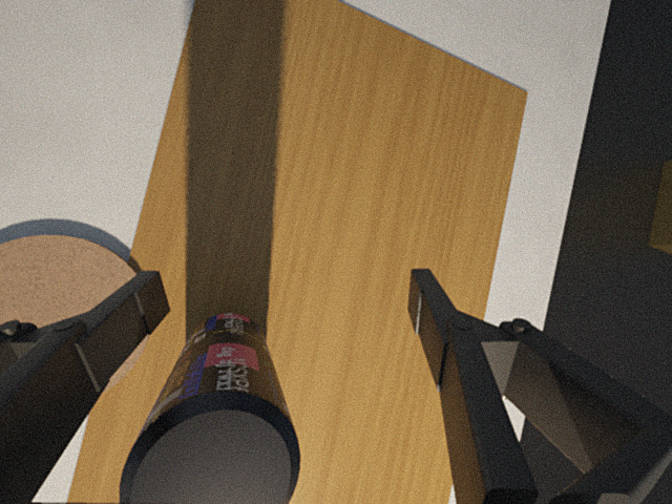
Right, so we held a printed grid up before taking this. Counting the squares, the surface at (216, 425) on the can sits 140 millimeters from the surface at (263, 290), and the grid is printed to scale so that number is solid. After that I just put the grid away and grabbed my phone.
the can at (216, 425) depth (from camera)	98 millimeters
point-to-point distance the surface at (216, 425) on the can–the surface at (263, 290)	140 millimeters
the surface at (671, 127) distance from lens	1674 millimeters
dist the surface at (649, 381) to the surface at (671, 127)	1315 millimeters
